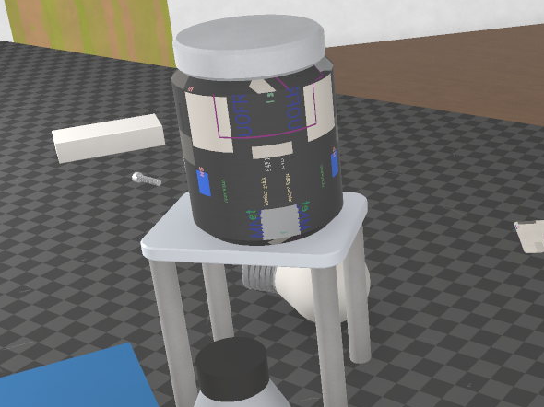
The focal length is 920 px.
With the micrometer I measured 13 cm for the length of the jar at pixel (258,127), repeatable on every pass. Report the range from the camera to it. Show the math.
True size = 13.0 cm (from the question)
Edges: (248, 16), (265, 244)
Size in pixels = √((265 - 248)² + (244 - 16)²) = 229 px
Distance from the camera = focal length · true size / size in pixels = 920 · 13.0 / 229 = 52.2 cm
